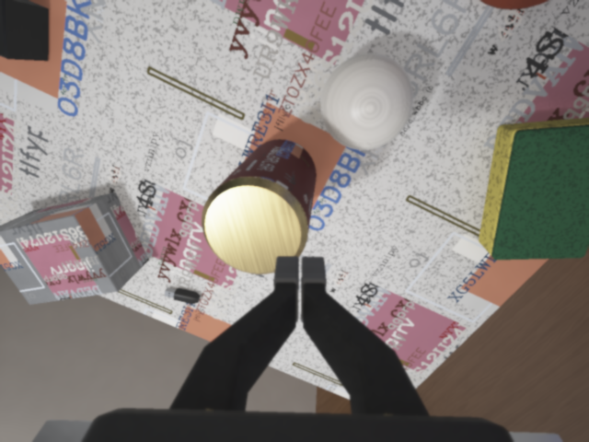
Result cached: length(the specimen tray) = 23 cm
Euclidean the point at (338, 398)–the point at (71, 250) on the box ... 140 cm
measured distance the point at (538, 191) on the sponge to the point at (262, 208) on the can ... 22 cm
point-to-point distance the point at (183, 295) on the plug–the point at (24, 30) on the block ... 27 cm
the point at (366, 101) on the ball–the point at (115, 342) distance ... 66 cm
